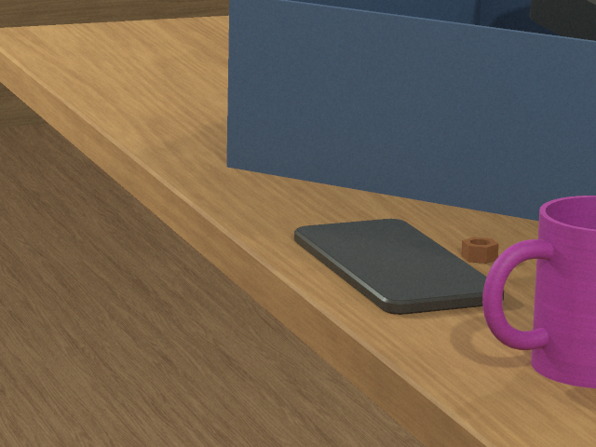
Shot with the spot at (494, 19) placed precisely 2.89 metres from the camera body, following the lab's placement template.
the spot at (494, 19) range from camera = 2.89 metres
